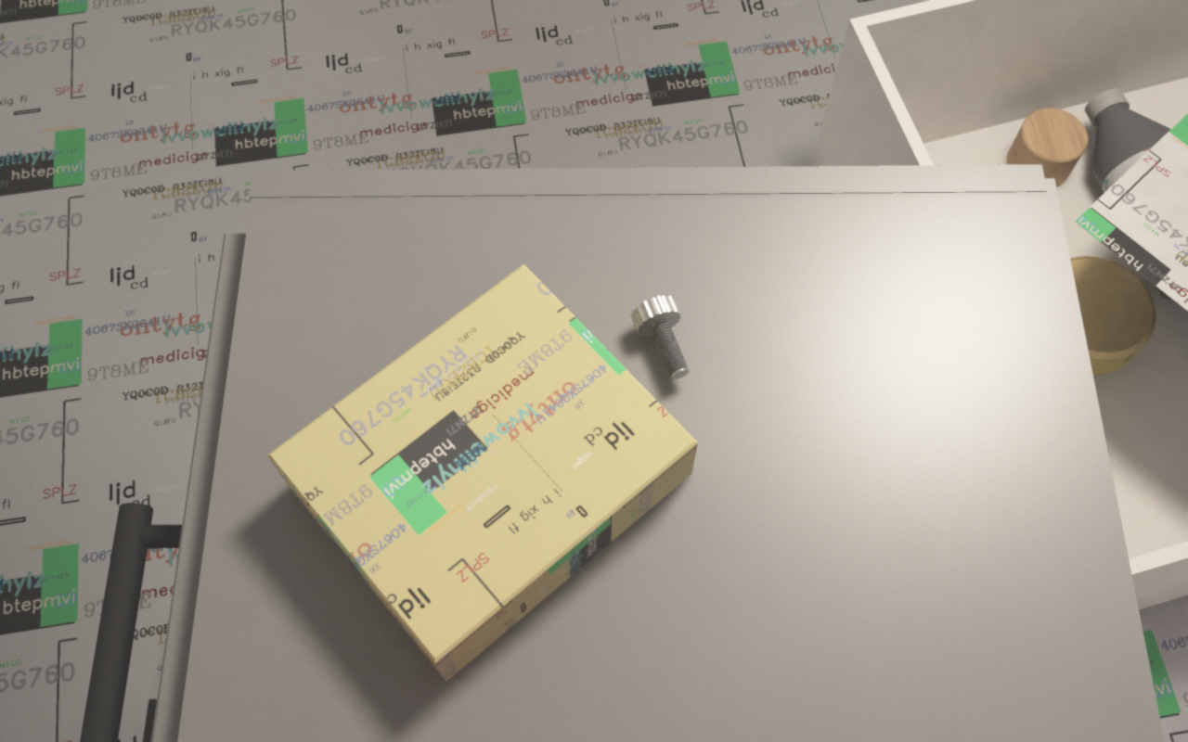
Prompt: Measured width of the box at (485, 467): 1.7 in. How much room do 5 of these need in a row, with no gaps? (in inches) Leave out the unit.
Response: 8.5

